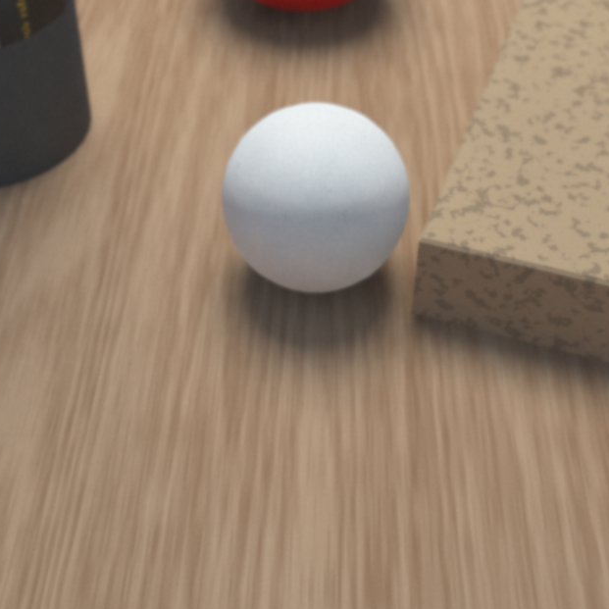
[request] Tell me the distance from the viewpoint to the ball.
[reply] In camera coordinates, the ball has a depth of 24.2 centimeters.
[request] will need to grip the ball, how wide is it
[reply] The ball measures 4.1 centimeters across.
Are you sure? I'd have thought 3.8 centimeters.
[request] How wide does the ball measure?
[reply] The ball measures 4.1 centimeters across.
